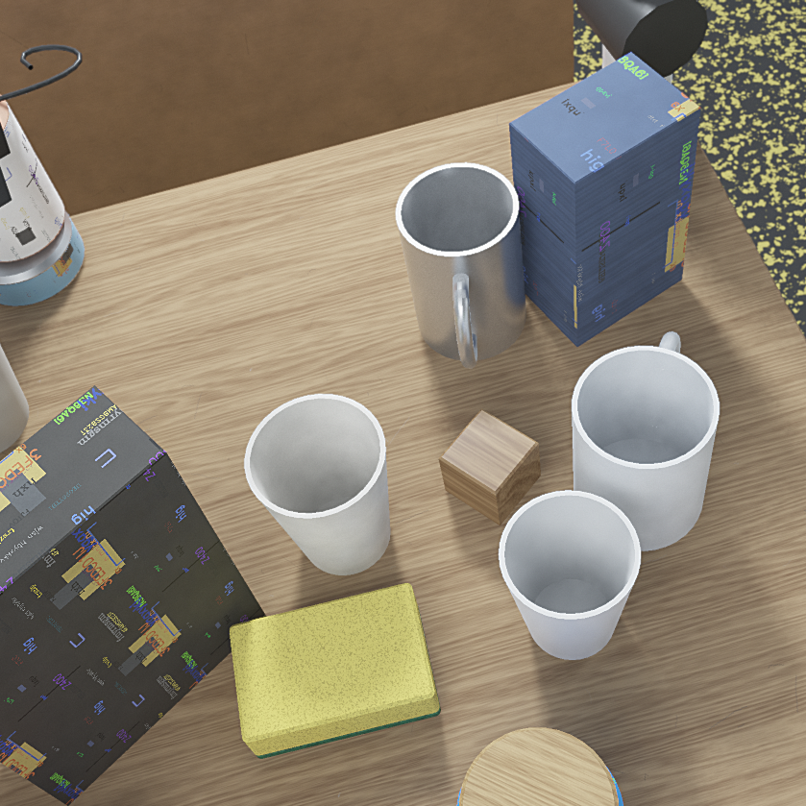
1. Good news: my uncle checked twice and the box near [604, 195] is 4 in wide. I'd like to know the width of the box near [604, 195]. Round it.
4 in
